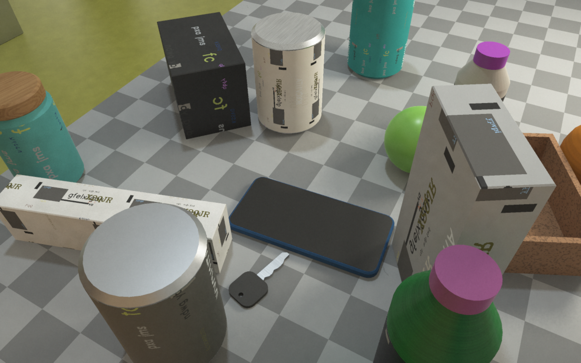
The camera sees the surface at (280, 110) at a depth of 0.471 m.
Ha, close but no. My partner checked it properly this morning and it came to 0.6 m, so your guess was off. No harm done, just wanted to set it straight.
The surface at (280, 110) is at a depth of 0.6 m.
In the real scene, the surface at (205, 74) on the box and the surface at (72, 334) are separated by 0.332 m, point to point.
